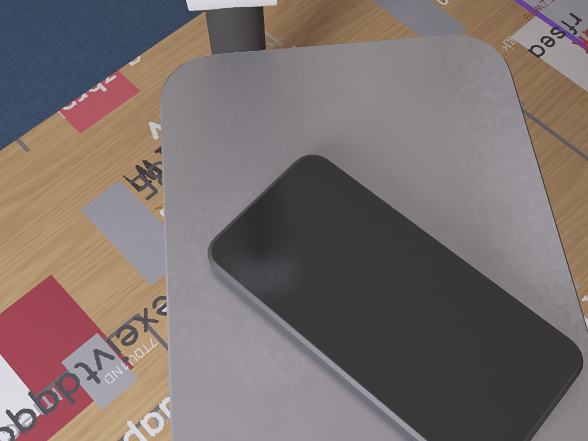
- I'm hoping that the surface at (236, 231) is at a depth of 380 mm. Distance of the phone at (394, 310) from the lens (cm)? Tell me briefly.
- Maybe 31 cm.
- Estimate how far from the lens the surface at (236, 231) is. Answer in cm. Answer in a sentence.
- The surface at (236, 231) sits about 32.8 cm away.
